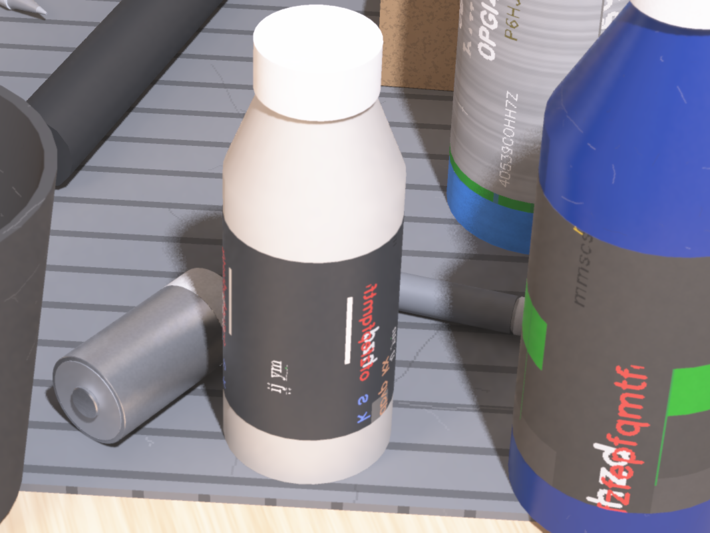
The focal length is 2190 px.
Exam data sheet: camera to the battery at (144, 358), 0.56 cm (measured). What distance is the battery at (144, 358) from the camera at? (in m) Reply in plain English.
It looks closer to 0.562 m, so I'd double-check that 0.56 cm.
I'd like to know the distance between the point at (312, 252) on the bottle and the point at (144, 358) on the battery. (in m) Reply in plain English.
About 0.069 m.
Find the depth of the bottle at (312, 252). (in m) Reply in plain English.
0.516 m.
